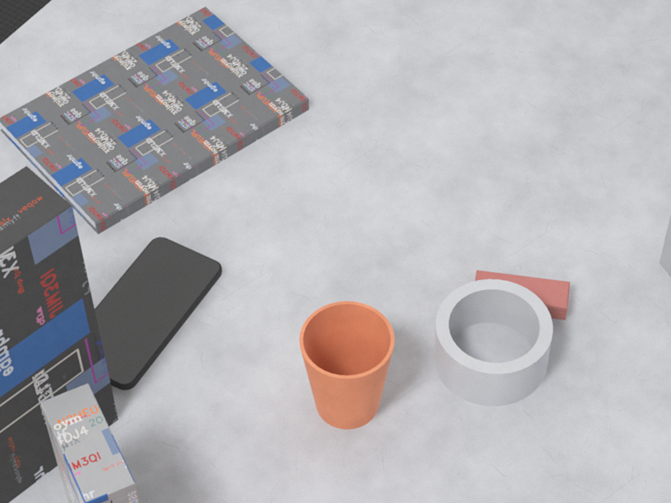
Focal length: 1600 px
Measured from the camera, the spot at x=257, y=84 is 155 cm away.
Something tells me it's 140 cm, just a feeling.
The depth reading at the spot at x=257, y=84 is 155 cm.
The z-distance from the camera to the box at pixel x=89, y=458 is 112 cm.
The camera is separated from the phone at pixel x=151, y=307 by 140 cm.
